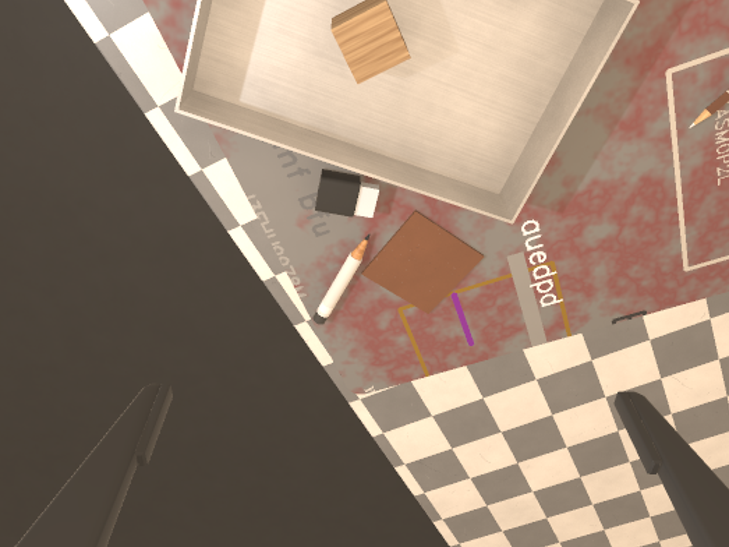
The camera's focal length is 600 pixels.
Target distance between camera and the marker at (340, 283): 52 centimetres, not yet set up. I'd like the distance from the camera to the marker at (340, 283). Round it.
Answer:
48 centimetres
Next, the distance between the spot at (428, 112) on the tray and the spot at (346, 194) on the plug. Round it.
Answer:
8 centimetres
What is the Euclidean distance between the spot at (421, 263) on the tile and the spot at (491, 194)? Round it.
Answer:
8 centimetres
